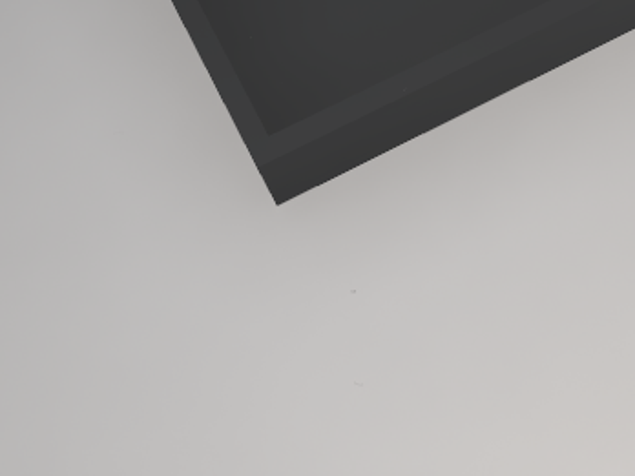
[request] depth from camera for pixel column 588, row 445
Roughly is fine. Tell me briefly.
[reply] It's about 14 cm away.
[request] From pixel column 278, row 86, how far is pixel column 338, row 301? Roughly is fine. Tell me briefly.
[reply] roughly 7 cm
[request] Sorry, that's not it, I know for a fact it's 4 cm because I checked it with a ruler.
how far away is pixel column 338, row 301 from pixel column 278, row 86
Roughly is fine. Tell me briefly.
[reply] I get 4 cm.
